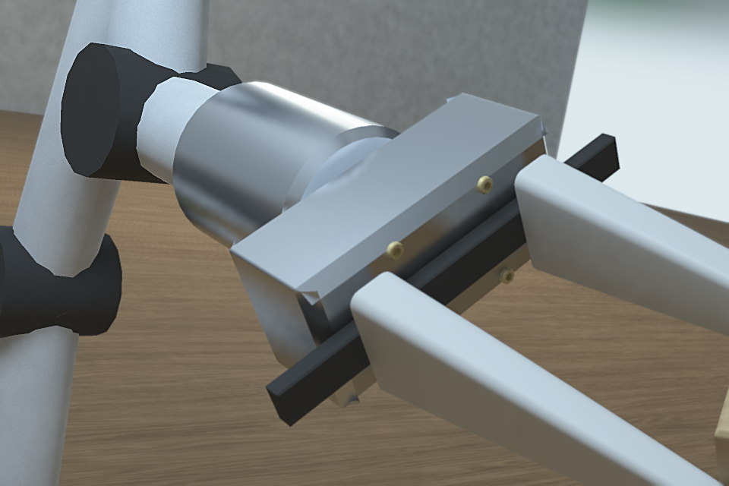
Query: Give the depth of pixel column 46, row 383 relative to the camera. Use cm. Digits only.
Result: 48.1
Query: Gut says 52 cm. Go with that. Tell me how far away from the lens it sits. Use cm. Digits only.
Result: 48.1
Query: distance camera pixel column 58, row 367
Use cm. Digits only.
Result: 48.4
